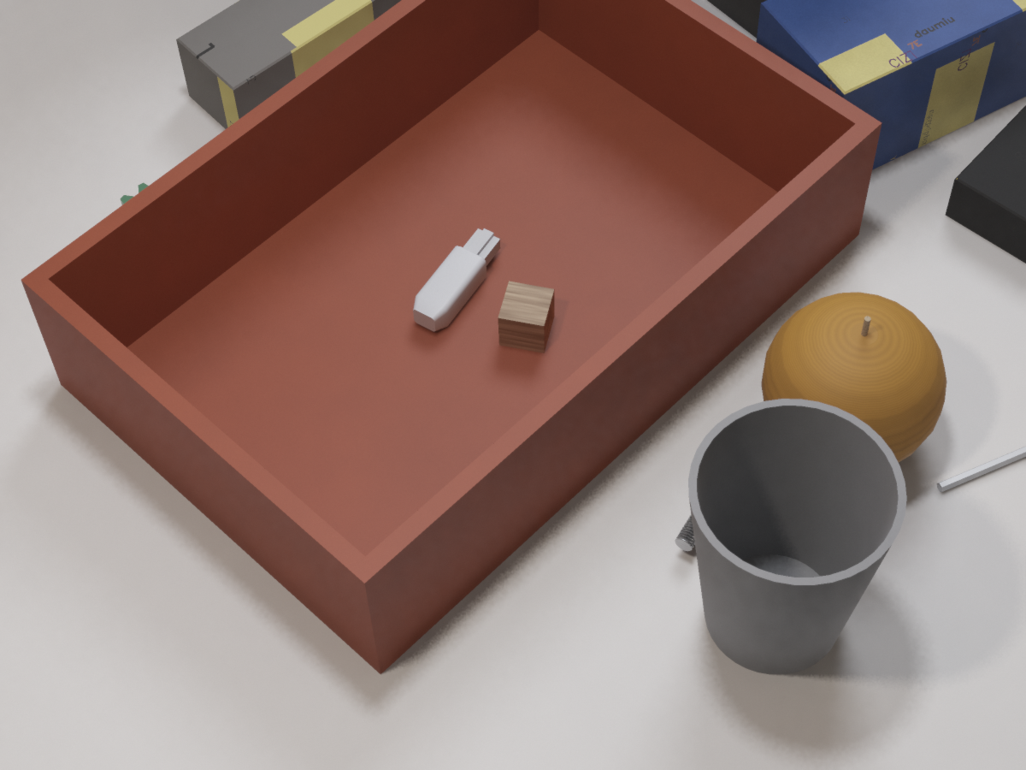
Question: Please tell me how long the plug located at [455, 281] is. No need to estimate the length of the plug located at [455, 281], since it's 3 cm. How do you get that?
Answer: Actual size = 3.0 cm, as given
So the length is 3.0 cm.
